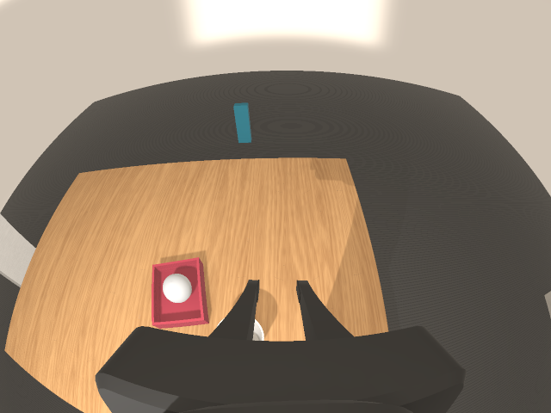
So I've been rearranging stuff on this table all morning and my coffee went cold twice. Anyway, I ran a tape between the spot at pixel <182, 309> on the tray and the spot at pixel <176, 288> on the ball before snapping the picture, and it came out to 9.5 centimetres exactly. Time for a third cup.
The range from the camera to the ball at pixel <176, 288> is 58.7 centimetres.
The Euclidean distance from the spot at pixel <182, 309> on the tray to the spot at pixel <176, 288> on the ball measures 9.5 centimetres.
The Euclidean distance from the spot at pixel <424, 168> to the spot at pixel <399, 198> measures 90.1 centimetres.
